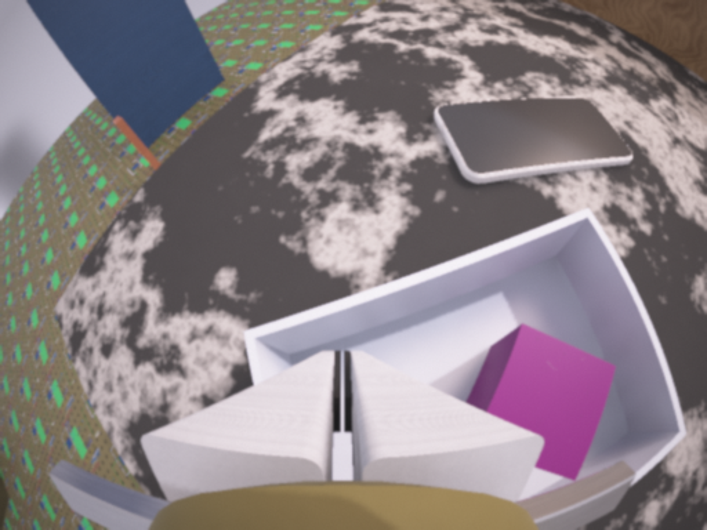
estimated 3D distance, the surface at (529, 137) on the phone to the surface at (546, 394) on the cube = 169 mm
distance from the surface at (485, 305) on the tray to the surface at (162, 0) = 2065 mm
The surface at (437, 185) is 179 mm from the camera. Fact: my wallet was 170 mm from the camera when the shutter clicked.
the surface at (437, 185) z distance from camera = 179 mm
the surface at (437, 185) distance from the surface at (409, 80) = 121 mm
